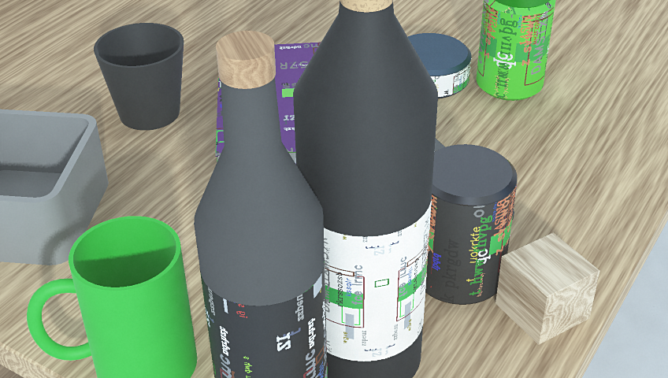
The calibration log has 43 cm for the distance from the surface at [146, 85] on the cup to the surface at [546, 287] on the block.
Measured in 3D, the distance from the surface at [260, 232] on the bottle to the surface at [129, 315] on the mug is 15 cm.
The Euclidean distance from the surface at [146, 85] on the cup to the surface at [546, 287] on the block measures 43 cm.
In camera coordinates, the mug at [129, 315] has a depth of 63 cm.
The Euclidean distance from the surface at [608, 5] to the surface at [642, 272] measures 86 cm.
